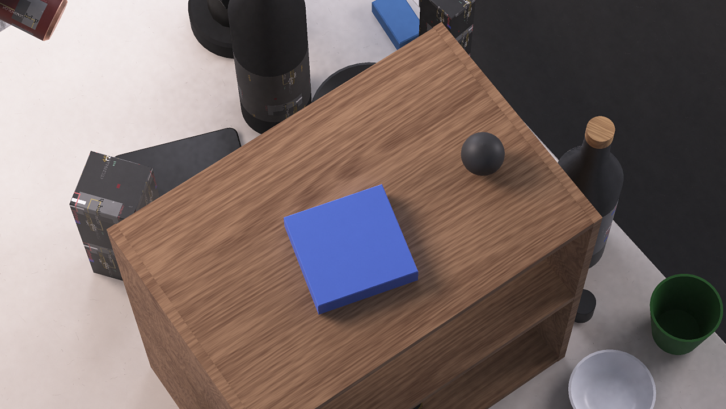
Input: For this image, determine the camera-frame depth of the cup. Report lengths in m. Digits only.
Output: 2.2
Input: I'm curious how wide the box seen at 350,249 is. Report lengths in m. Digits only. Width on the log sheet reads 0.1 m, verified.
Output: 0.1
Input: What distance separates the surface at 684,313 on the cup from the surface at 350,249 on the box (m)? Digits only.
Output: 0.56
